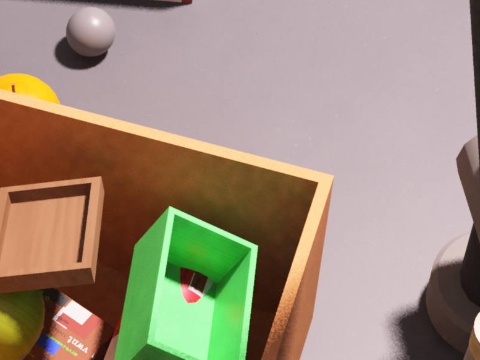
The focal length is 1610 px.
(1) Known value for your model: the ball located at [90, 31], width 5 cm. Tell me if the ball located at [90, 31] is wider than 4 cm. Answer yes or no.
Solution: yes
